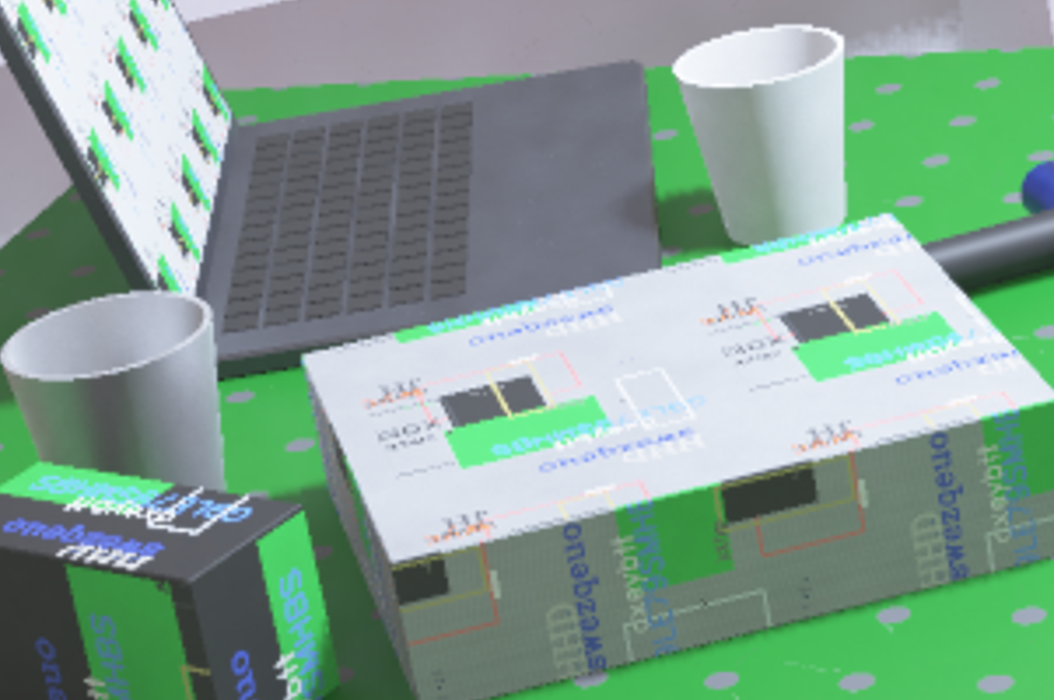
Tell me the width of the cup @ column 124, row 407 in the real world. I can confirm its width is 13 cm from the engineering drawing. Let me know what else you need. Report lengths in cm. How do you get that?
Actual span ≈ 13.0 cm, as given
No estimate is needed, so the answer is 13.0 cm.
